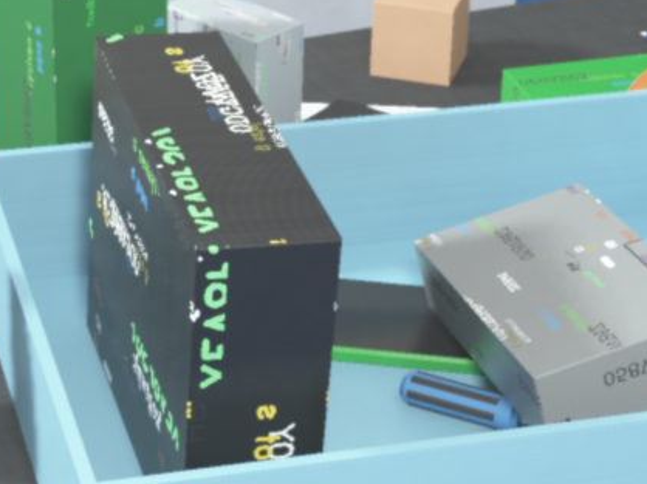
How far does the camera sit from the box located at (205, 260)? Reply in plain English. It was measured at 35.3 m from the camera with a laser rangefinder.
It looks closer to 35.3 inches, so I'd double-check that 35.3 m.
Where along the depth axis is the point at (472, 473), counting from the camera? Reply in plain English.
I'd say 36.9 inches.
